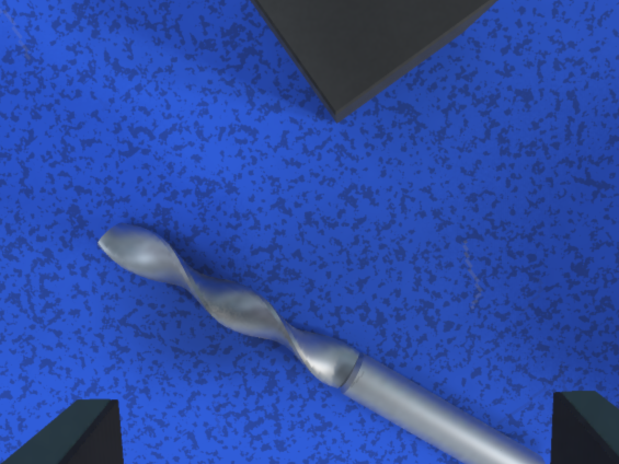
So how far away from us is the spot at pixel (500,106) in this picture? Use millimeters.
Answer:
110 millimeters
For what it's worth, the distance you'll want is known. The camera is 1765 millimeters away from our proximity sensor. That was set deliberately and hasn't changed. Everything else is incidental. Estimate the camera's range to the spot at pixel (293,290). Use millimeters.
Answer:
120 millimeters
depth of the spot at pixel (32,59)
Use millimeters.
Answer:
115 millimeters
